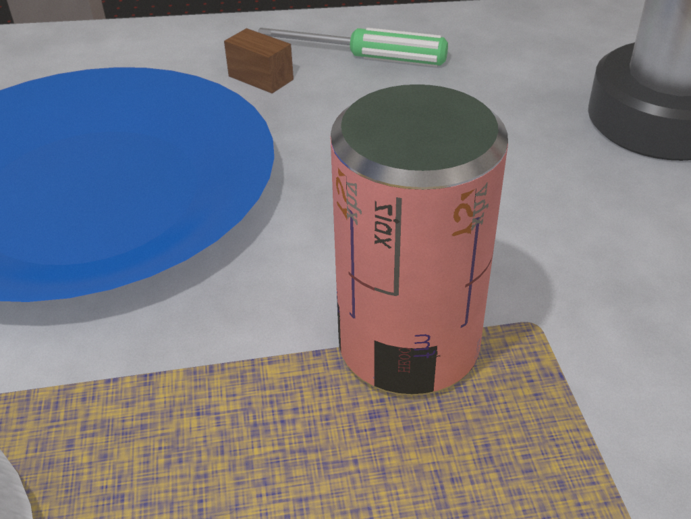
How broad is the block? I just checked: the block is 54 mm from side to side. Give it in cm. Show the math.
Physical size = 5.4 cm, as given
So the width is 5.4 cm.
